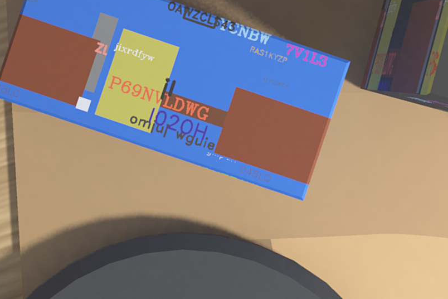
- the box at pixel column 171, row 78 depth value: 68.5 cm
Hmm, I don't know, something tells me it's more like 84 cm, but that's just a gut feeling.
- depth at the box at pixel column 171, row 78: 68.5 cm
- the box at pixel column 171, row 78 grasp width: 4 cm
